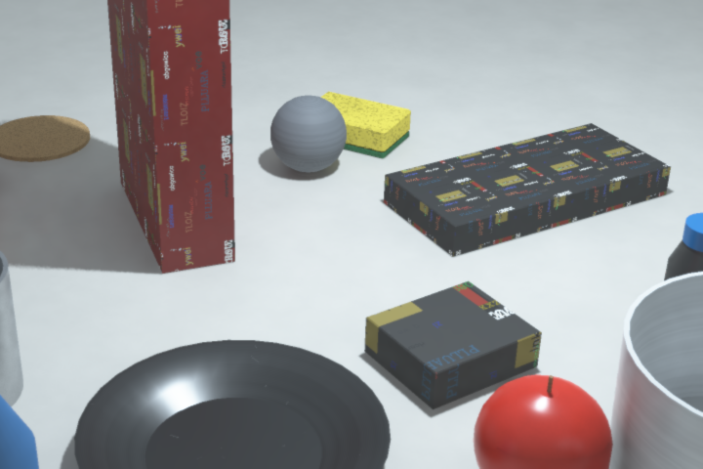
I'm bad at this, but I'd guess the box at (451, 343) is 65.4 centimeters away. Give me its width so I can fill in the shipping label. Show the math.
Depth ≈ 79.4 cm
Endpoints: (385, 369), (516, 315)
Apparent span = √((516 − 385)² + (369 − 315)²) = 142 px
Focal length ≈ 1200 px
True span = depth × apparent span ÷ focal length = 79.4 × 142 ÷ 1200 = 9.4 cm
